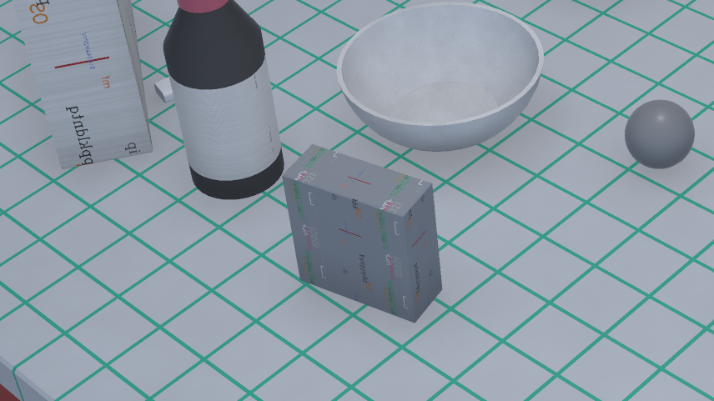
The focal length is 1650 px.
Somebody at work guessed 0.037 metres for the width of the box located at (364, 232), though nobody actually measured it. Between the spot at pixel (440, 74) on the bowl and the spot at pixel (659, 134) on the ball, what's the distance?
0.164 metres.

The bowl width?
0.12 metres.

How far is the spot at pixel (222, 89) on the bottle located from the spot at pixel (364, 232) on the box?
0.13 metres.

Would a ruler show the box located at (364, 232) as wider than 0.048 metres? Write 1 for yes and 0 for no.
1

